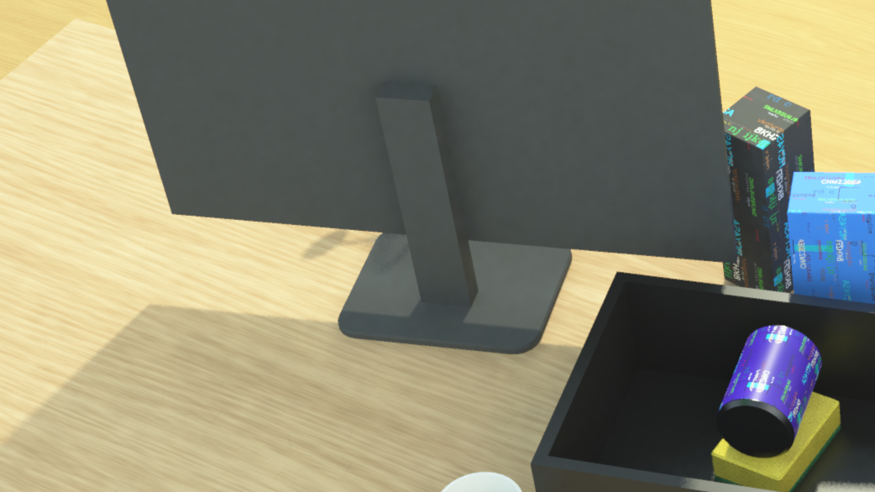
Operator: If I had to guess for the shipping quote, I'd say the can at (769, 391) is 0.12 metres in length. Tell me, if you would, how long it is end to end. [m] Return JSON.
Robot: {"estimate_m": 0.13}
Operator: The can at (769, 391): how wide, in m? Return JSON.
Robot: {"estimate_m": 0.07}
